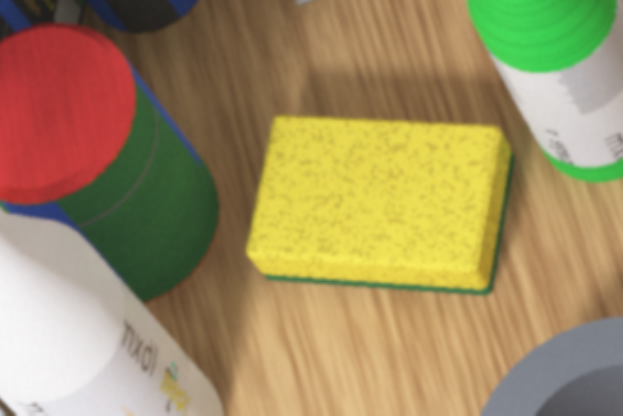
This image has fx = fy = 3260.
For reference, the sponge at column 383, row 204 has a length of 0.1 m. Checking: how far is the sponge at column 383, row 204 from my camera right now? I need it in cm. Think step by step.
Real size = 10.0 cm (from the question)
Edges: (258, 194), (504, 211)
Size in the image = sqrt((504 - 258)^2 + (211 - 194)^2) = 247 px
Distance = focal length * real size / size in the image = 3260 * 10.0 / 247 = 132.0 cm
